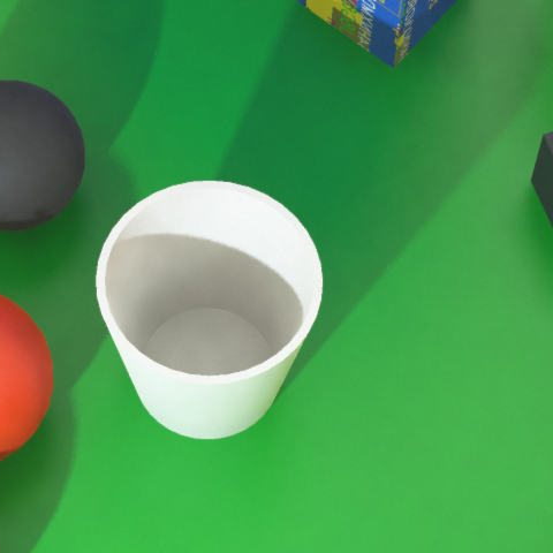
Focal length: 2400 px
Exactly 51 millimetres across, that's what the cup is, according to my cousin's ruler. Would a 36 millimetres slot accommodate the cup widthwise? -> No
